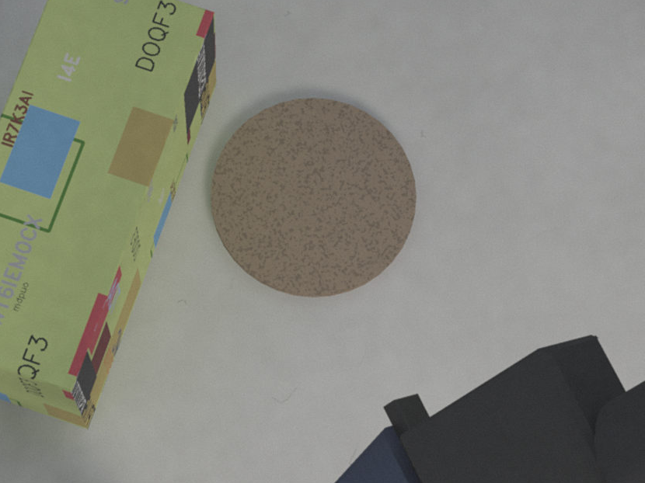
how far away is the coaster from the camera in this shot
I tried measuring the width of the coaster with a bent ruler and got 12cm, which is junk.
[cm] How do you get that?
True span ~ 9.0 cm
Endpoints: (221, 151), (404, 243)
Span in pixels = sqrt((404 - 221)**2 + (243 - 151)**2) = 205 px
Focal length ~ 1900 px
Depth = focal length * true span / span in pixels = 1900 * 9.0 / 205 = 83.4 cm
